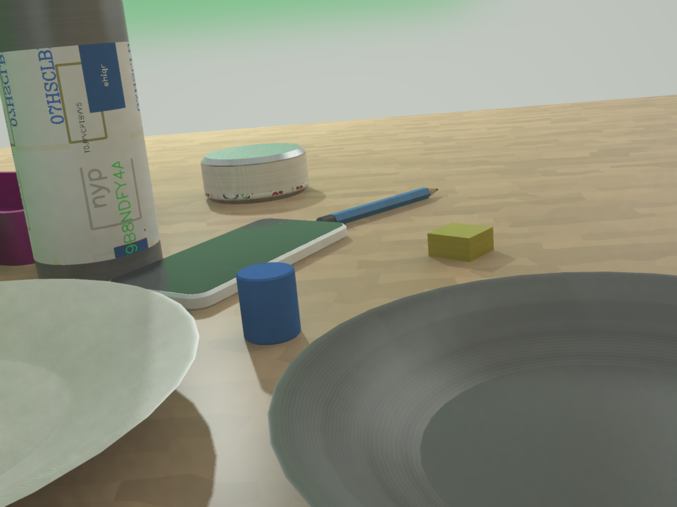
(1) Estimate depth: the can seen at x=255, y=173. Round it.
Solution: ~23 in
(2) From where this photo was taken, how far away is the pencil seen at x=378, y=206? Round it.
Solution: ~20 in
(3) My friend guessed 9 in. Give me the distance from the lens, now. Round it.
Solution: ~20 in
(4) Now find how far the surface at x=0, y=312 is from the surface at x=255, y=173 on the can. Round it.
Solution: ~11 in
